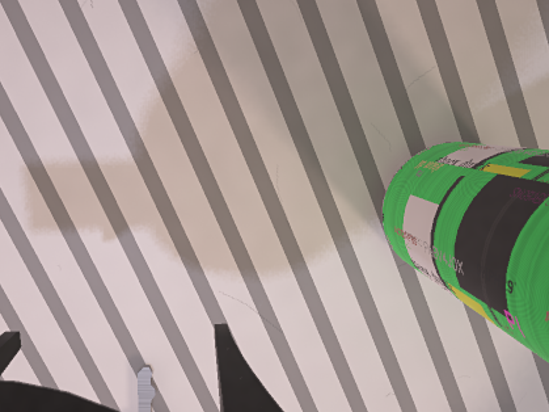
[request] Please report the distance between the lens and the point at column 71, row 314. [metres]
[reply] Approx. 0.205 meters.
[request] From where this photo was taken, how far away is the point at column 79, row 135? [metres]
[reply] Approx. 0.194 meters.
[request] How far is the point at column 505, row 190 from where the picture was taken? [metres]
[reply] Approx. 0.142 meters.
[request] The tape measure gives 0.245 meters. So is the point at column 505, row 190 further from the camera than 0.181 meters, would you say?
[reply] Yep.
